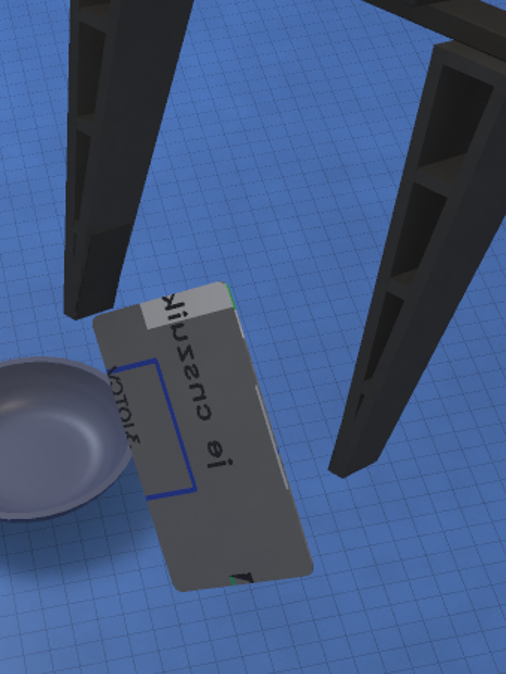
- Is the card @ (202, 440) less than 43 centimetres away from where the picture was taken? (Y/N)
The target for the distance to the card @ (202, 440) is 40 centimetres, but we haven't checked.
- N
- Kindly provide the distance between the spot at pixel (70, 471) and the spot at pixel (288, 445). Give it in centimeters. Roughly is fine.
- 9 centimetres
